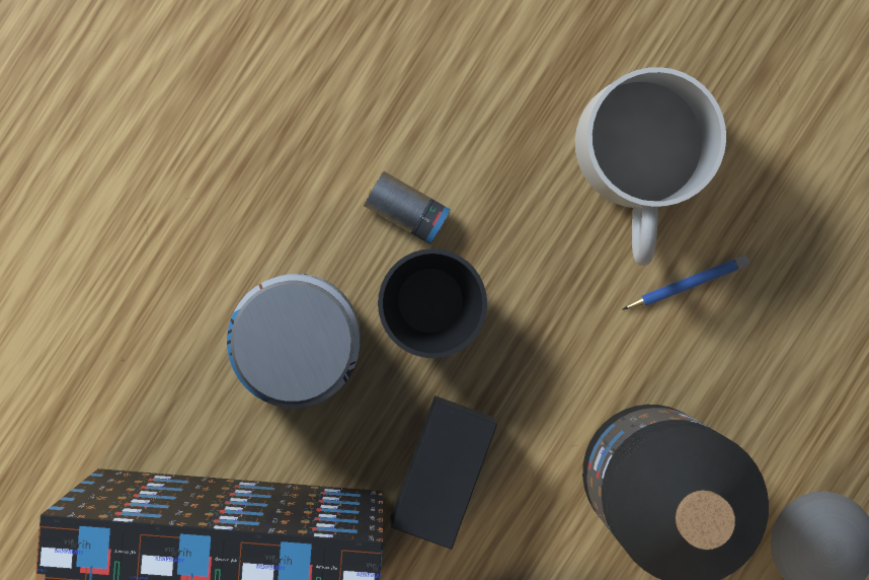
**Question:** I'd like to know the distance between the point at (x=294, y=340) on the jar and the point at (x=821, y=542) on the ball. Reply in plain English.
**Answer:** A straight line from the point at (x=294, y=340) on the jar to the point at (x=821, y=542) on the ball would be 0.35 m long.

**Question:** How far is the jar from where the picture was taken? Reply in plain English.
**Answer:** In camera coordinates, the jar has a depth of 1.69 m.

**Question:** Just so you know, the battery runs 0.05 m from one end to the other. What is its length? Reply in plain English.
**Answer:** The true length of the battery, not its pixel size, is 0.05 m.

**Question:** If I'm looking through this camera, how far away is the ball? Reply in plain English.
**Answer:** The distance from the camera to the ball is 1.72 m.

